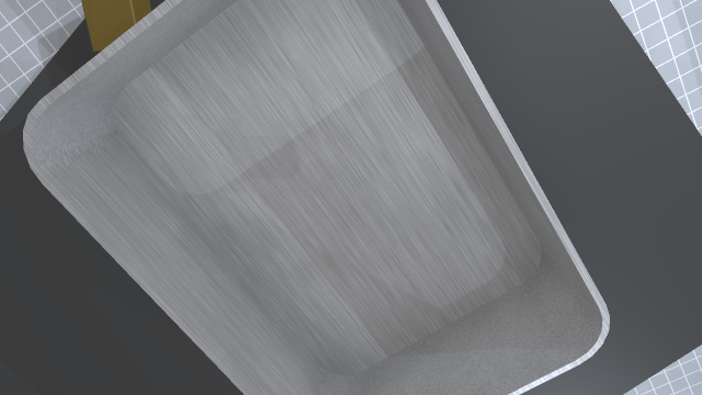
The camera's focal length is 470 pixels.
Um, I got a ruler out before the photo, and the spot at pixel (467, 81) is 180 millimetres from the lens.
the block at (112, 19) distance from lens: 210 millimetres
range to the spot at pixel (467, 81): 180 millimetres
